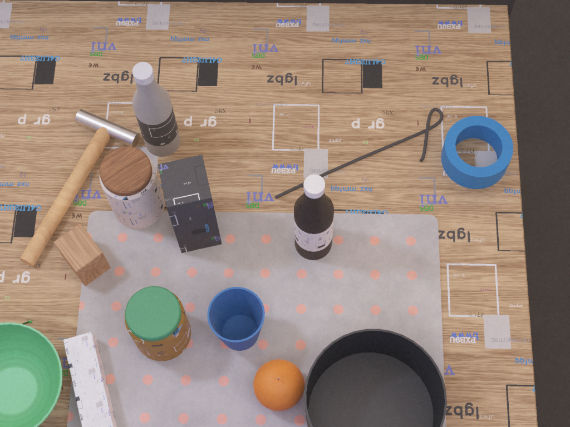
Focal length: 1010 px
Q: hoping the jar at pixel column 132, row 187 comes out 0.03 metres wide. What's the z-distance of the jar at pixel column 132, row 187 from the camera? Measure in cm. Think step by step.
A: Physical size ≈ 8.2 cm
Edge pixels: (105, 196), (157, 178)
Size in pixels = √((157 − 105)² + (196 − 178)²) = 55 px
Distance = focal length × physical size ÷ size in pixels = 1010 × 8.2 ÷ 55 = 150.6 cm
